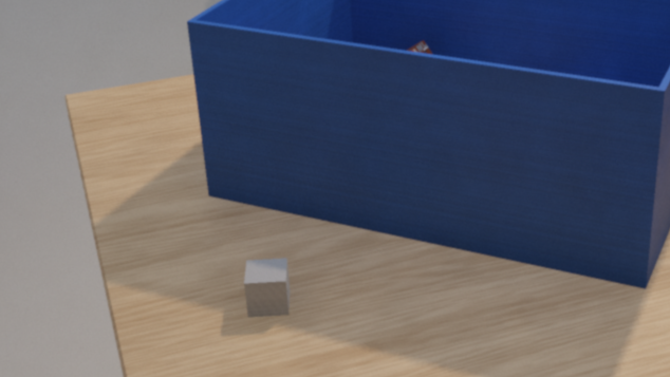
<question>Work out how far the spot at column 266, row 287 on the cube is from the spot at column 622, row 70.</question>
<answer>About 465 mm.</answer>
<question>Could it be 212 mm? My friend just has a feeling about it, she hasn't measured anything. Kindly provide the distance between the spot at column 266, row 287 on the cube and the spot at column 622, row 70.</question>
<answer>About 465 mm.</answer>
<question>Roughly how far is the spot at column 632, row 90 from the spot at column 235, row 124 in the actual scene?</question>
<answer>About 351 mm.</answer>
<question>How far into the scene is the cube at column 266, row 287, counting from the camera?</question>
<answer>About 830 mm.</answer>
